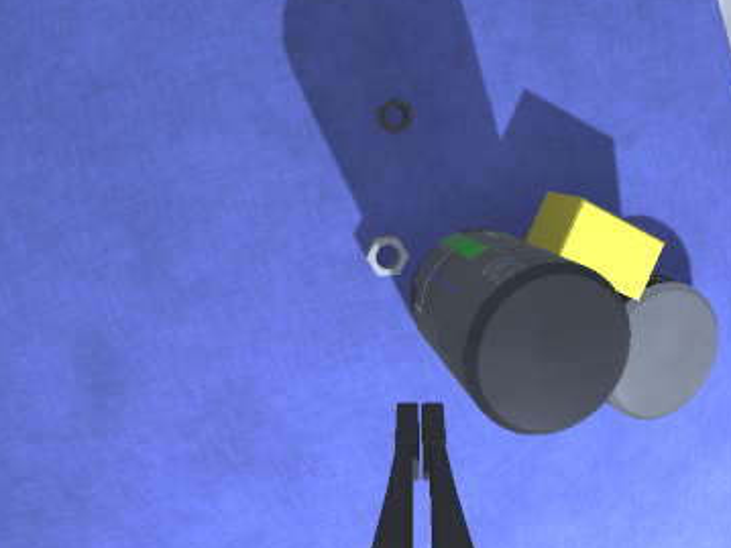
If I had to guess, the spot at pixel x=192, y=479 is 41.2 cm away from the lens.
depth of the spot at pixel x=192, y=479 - 35 cm.
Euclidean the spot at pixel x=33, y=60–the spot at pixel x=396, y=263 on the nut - 22.2 cm.
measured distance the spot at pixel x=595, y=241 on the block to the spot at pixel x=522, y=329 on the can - 9.4 cm.
